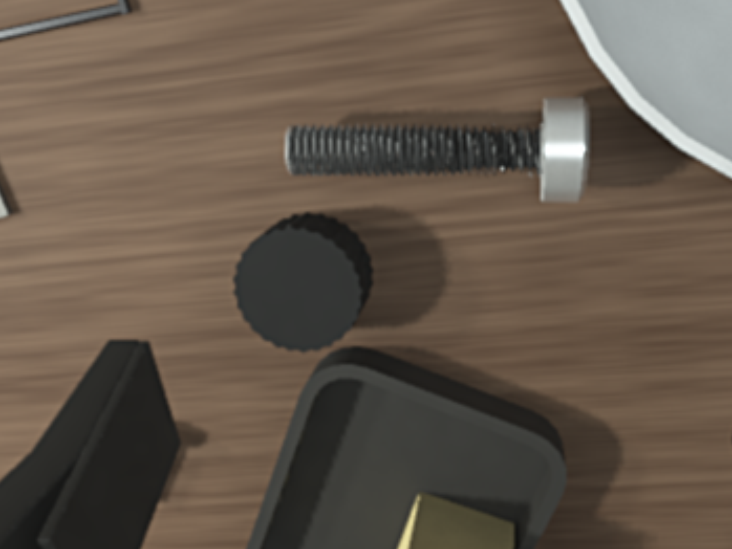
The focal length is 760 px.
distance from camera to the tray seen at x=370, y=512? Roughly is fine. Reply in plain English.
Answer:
The tray seen at x=370, y=512 is at a depth of 29 cm.
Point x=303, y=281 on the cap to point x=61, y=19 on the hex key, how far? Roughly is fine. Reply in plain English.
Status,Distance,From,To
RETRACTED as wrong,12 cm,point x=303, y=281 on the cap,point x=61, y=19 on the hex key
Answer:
Between point x=303, y=281 on the cap and point x=61, y=19 on the hex key, the distance is 11 cm.
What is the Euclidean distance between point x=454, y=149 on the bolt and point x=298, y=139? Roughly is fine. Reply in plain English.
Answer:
The straight-line distance between point x=454, y=149 on the bolt and point x=298, y=139 is 5 cm.
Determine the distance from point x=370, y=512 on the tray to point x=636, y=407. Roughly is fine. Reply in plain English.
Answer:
The Euclidean distance from point x=370, y=512 on the tray to point x=636, y=407 measures 11 cm.
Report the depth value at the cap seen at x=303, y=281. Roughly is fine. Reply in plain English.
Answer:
The cap seen at x=303, y=281 sits 24 cm from the camera.
